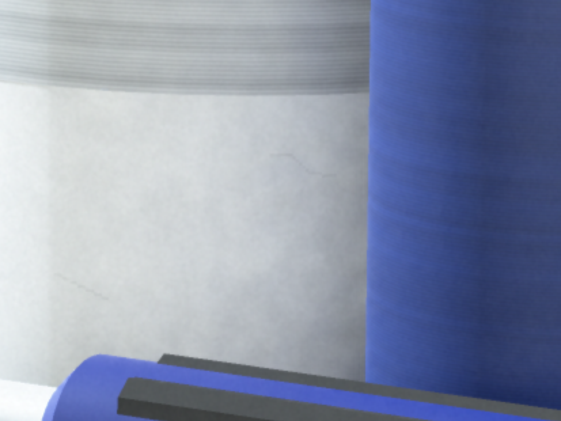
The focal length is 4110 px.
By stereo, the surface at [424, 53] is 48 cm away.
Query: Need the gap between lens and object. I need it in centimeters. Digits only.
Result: 48
